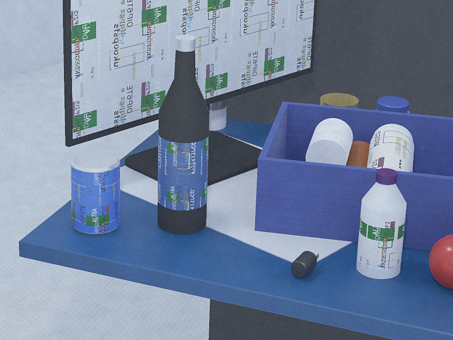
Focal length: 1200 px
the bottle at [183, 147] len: 0.31 m
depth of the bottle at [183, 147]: 1.78 m
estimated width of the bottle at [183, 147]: 0.07 m
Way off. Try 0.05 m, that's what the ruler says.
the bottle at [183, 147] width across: 0.05 m
